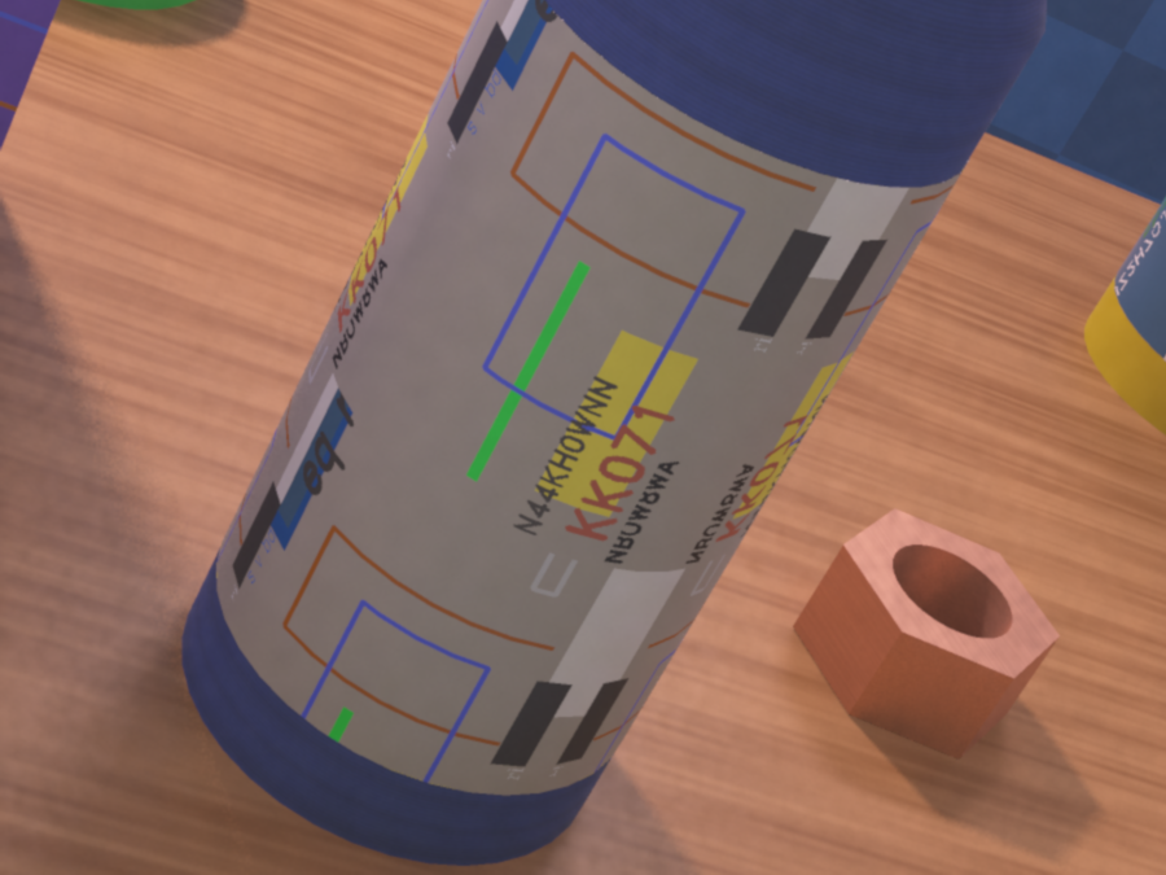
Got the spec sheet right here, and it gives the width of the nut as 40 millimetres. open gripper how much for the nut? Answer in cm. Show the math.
True size = 4.0 cm (your figure)
There's nothing to calculate: the width is 4.0 cm.
